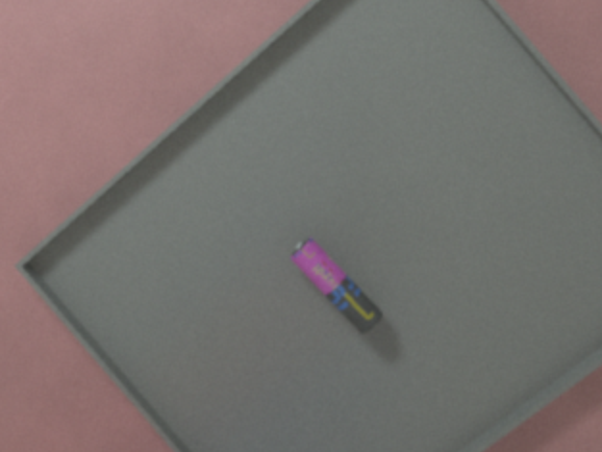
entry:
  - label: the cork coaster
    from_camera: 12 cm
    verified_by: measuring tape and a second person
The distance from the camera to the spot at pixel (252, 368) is 35.7 cm.
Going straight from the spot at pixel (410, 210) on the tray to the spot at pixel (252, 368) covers 11.1 cm.
